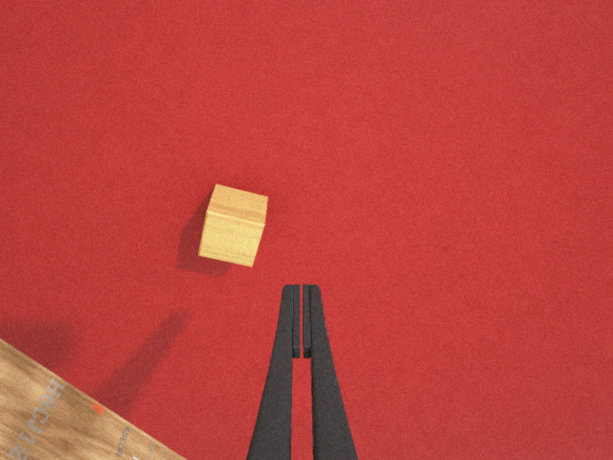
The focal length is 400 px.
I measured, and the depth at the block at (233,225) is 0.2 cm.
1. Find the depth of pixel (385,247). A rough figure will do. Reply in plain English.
I'd say 0.24 m.
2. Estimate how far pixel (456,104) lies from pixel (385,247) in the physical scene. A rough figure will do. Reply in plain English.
Looks like 0.09 m.
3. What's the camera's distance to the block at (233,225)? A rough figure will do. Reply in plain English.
0.2 cm can't be right. It looks like about 0.2 m.
